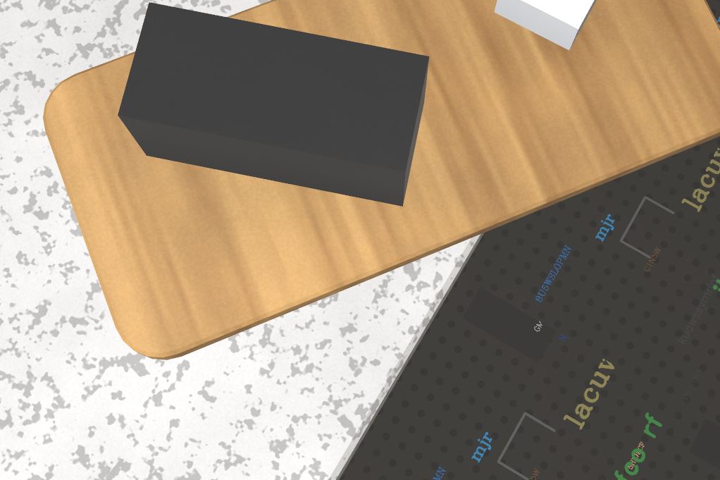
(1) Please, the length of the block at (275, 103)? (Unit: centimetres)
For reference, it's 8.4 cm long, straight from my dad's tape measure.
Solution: 8.4 cm
